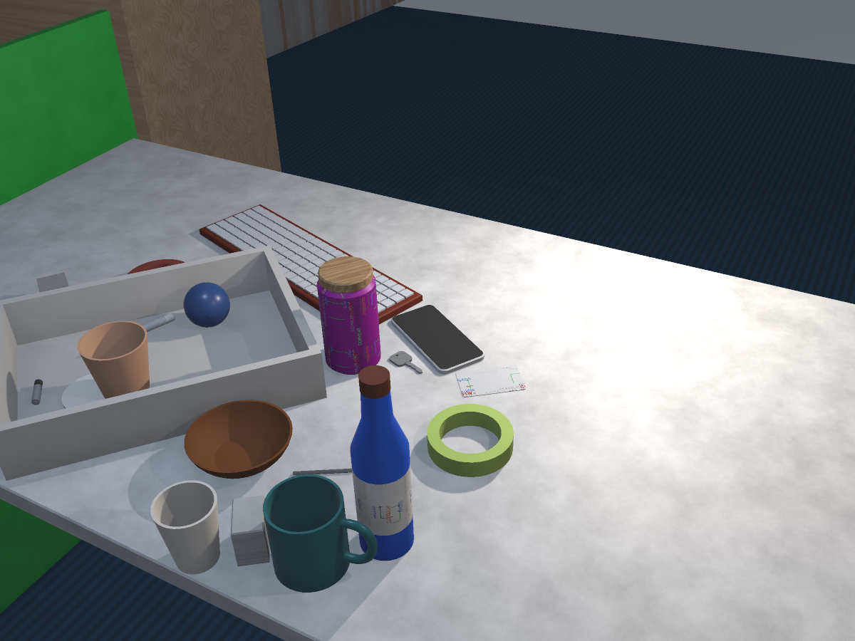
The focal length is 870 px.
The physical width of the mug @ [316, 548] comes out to 9.2 cm.
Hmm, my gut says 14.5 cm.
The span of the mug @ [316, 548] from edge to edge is 9.2 cm.
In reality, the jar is 7.5 cm wide.
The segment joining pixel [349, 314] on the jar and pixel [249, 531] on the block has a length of 33.4 cm.
